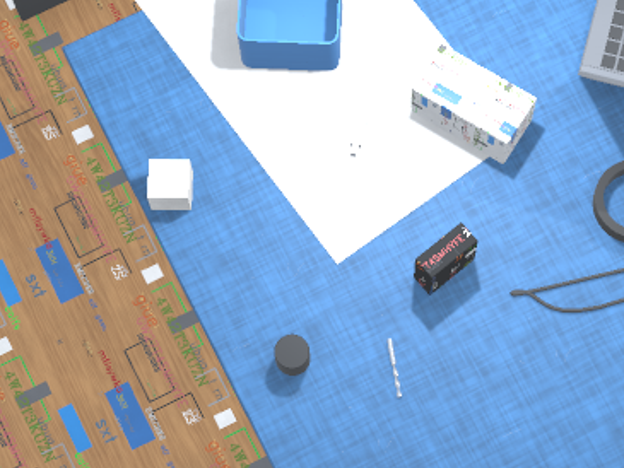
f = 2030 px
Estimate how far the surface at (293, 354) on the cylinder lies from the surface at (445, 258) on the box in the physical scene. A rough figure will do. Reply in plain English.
They're about 0.2 m apart.
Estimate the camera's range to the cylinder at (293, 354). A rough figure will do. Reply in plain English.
Looks like 2.3 m.
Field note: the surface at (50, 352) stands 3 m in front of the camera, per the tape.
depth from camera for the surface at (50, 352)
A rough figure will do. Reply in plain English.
3 m from the camera.
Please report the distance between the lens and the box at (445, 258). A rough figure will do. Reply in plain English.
Depth: 2.3 m.
